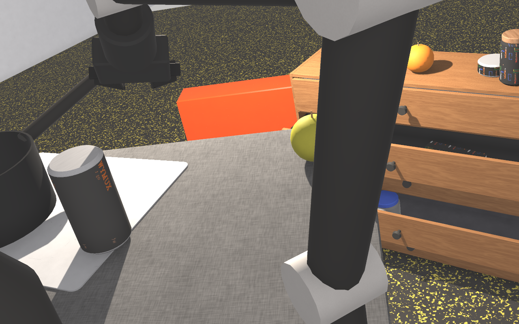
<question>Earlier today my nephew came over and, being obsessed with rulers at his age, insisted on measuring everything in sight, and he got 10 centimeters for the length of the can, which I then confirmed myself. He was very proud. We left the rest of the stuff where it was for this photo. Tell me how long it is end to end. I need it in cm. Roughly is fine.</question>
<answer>10 centimeters</answer>
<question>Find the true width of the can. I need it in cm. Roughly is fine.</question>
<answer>5 centimeters</answer>
